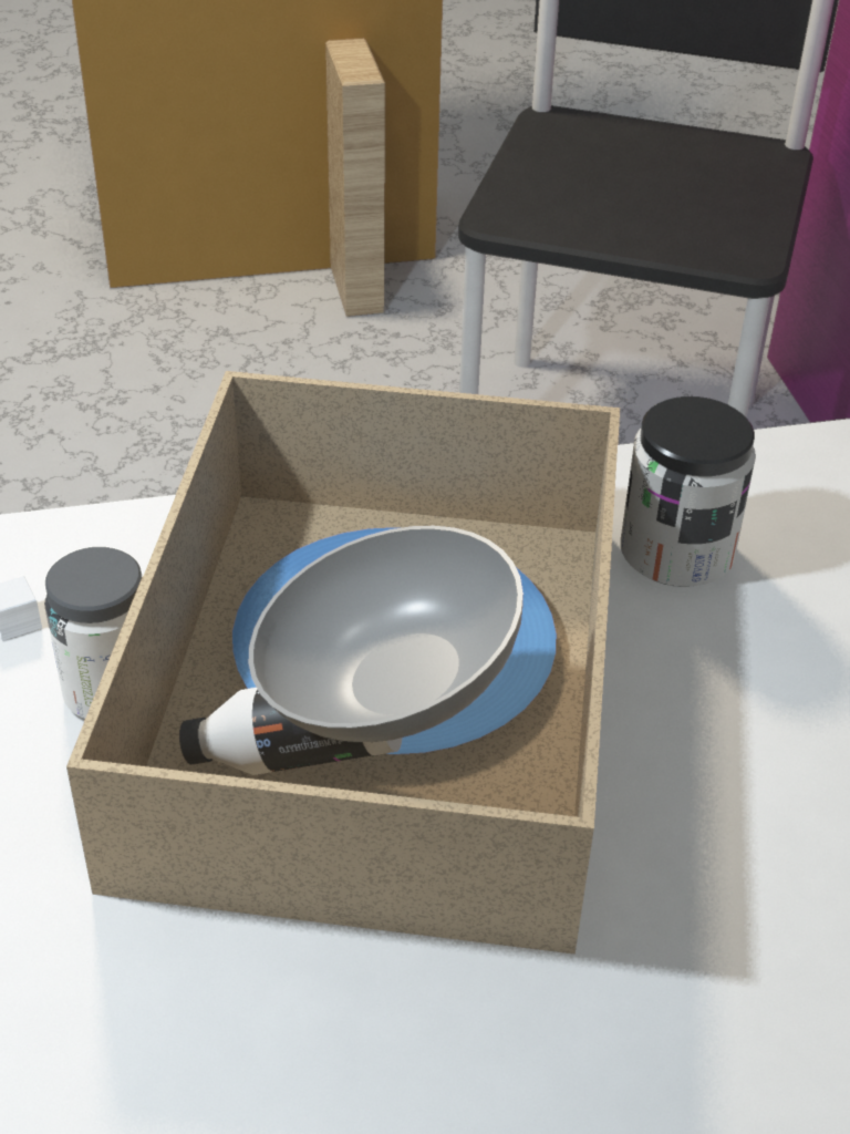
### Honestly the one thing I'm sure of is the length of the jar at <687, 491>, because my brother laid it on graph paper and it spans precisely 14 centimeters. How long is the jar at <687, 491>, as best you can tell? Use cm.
14

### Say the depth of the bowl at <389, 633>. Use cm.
97.8

